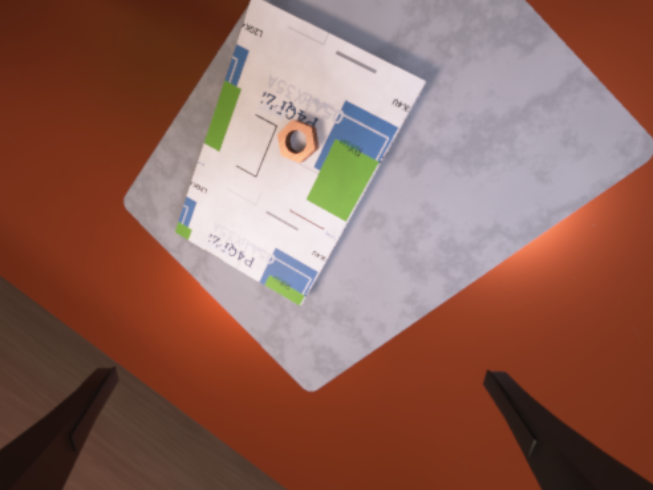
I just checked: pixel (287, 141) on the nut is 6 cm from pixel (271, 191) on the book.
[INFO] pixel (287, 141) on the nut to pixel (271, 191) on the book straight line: 6 cm
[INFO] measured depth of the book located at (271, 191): 43 cm
